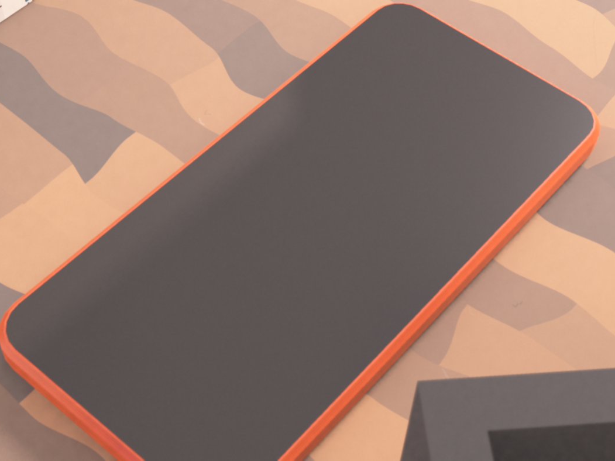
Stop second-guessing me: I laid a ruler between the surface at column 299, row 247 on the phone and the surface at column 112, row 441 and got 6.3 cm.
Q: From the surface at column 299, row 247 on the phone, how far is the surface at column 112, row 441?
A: 6.3 cm
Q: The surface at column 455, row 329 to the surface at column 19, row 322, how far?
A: About 9.8 cm
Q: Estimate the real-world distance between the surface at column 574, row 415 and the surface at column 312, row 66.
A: About 15.5 cm
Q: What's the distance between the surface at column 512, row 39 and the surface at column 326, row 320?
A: About 11.3 cm
